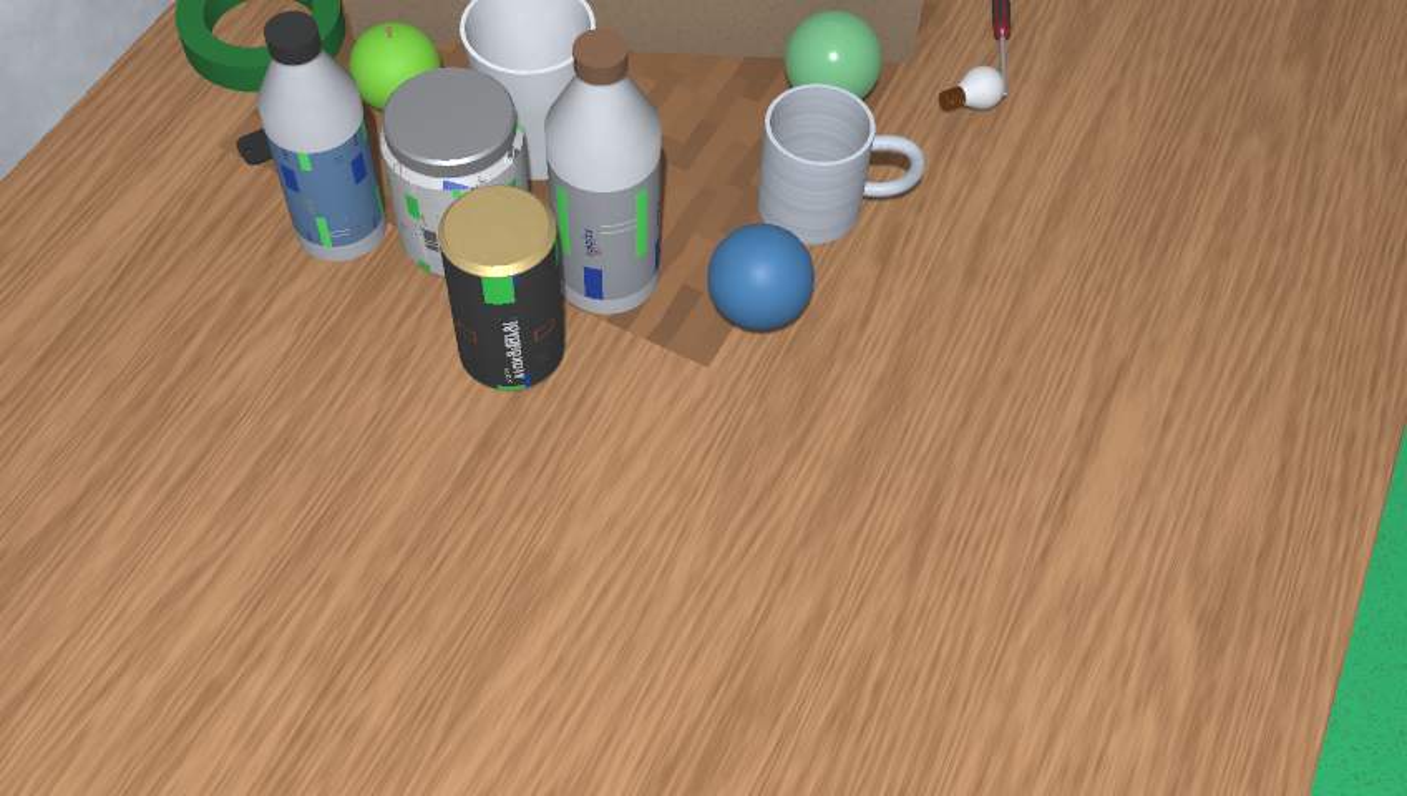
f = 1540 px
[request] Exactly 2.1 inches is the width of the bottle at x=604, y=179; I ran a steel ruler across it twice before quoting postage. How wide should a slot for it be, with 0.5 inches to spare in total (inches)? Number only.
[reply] 2.6
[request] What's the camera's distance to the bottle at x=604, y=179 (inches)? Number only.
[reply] 28.6
